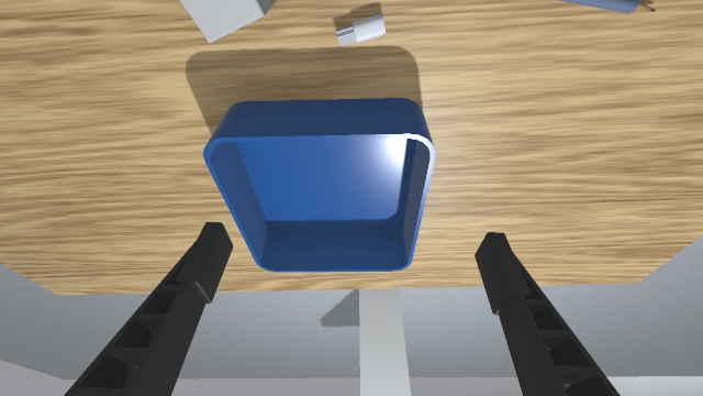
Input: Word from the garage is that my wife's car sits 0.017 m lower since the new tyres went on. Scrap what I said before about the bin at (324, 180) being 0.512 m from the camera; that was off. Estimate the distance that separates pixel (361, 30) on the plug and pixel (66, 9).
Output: about 0.244 m
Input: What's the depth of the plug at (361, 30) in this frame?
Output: about 0.234 m
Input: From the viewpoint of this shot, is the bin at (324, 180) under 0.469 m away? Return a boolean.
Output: true
